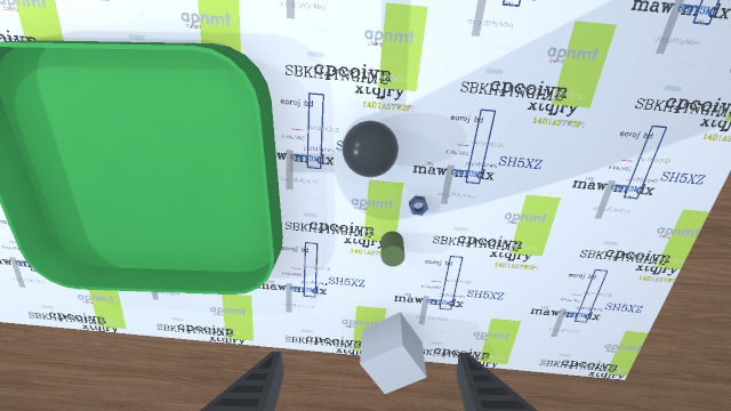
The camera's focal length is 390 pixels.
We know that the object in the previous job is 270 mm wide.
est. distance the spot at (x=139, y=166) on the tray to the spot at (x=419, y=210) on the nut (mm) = 321
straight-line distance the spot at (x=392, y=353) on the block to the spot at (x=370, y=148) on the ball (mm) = 254
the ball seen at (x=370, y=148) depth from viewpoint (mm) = 372
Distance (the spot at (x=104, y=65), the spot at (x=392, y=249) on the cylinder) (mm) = 355
